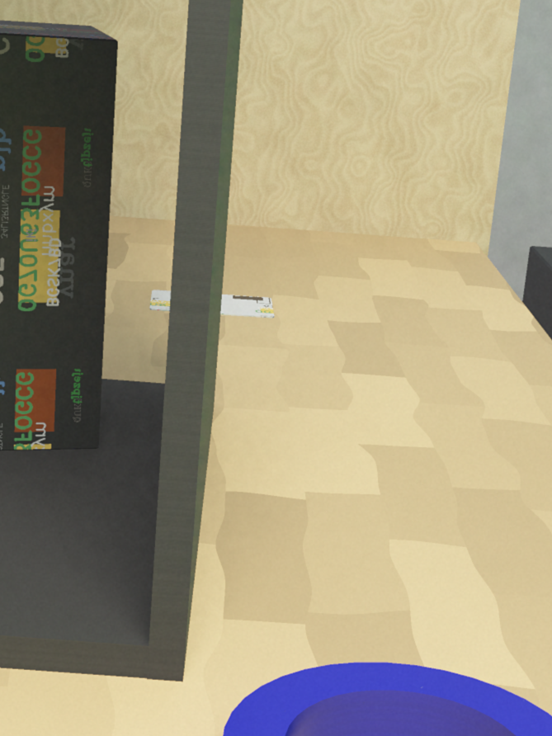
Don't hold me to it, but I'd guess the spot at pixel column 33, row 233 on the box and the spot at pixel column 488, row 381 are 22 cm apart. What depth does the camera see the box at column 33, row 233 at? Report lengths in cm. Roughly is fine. 66 cm
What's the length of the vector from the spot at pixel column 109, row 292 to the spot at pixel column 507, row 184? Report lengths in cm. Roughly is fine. 323 cm
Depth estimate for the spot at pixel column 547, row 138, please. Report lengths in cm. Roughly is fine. 407 cm
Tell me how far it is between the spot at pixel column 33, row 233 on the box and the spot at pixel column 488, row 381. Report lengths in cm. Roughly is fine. 35 cm
